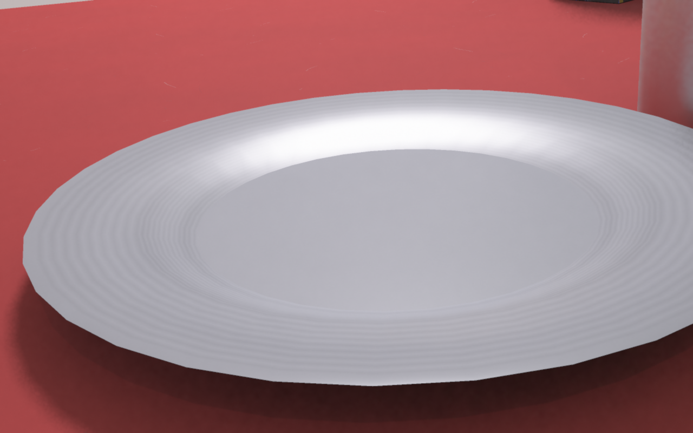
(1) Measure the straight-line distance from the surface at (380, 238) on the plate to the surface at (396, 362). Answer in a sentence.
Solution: As the crow flies, the surface at (380, 238) on the plate to the surface at (396, 362) is 7 centimeters.
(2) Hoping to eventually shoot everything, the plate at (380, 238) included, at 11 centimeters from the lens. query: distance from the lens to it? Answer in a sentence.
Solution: The camera sees the plate at (380, 238) at a depth of 21 centimeters.
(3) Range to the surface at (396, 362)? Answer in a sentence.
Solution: The surface at (396, 362) is at a depth of 14 centimeters.
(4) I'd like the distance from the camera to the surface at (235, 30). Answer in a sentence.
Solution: The surface at (235, 30) is at a depth of 56 centimeters.
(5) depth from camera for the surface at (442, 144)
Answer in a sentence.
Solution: Relative to the camera, the surface at (442, 144) sits at a depth of 28 centimeters.
